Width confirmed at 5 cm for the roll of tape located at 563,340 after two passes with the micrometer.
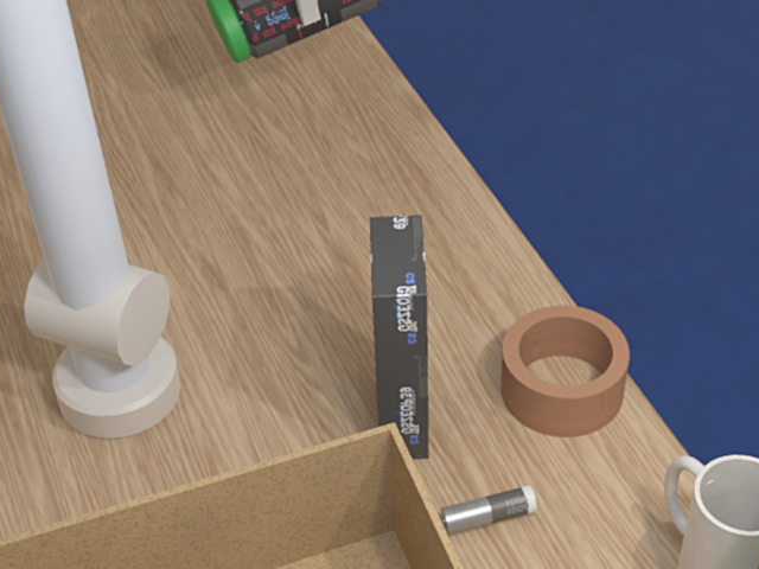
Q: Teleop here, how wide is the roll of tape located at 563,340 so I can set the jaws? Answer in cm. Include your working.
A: Actual span ≈ 5.0 cm (as stated)
No estimate is needed, so the answer is 5.0 cm.
